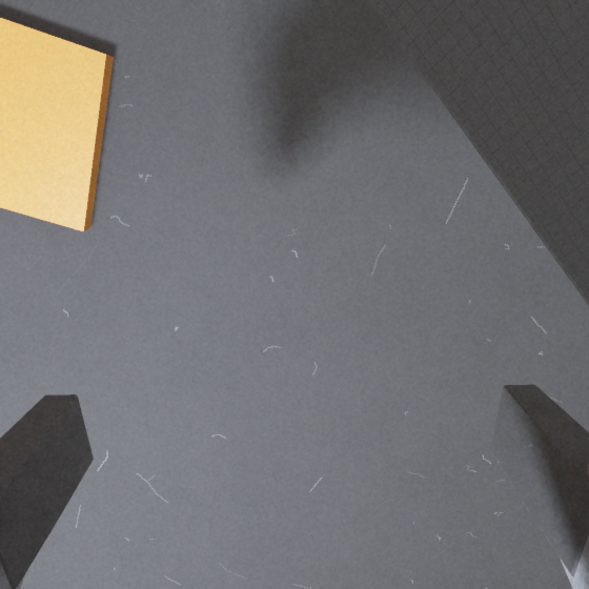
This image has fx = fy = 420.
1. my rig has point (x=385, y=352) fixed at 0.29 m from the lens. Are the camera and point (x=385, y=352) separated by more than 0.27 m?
Yes
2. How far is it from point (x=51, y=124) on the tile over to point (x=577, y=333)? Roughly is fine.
0.35 m
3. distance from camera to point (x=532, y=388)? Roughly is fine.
0.12 m
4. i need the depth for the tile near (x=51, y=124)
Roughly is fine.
0.22 m
